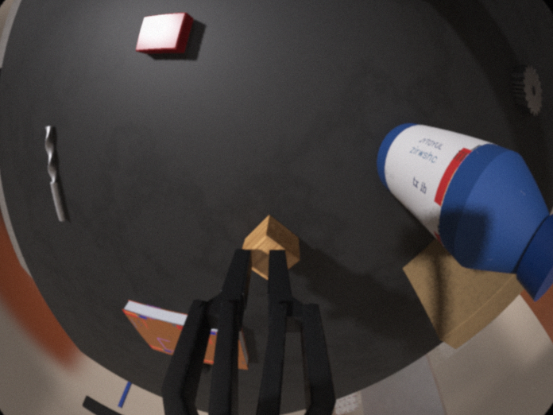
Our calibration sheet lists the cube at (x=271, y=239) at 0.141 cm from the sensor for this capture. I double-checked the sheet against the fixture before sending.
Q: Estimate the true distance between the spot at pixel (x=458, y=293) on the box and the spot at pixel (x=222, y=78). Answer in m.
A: 0.244 metres
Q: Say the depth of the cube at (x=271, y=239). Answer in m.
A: Roughly 0.141 metres. The 0.141 cm figure must have the wrong number or unit.
